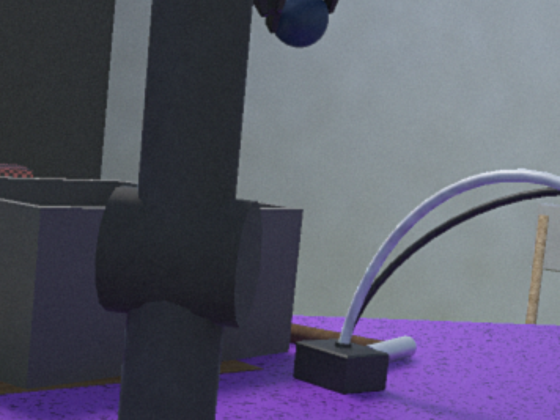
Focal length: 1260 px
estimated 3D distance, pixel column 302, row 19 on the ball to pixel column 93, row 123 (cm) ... 451
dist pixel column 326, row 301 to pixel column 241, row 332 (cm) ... 369
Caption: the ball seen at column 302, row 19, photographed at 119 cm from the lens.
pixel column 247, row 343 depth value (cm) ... 141
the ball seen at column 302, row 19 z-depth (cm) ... 119
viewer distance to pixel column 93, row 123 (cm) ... 560
